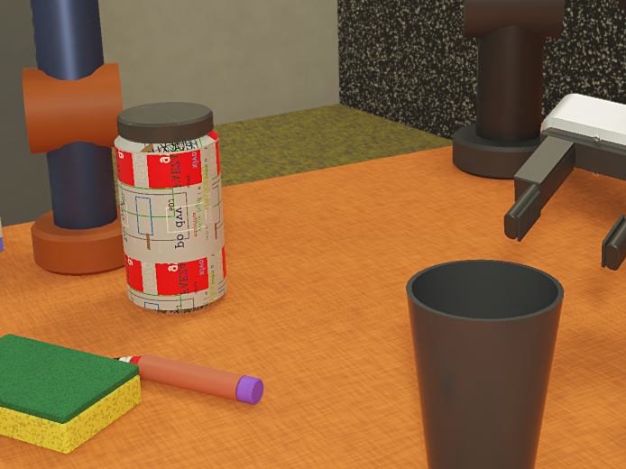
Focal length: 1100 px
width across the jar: 75 millimetres
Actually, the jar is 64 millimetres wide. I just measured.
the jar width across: 64 millimetres
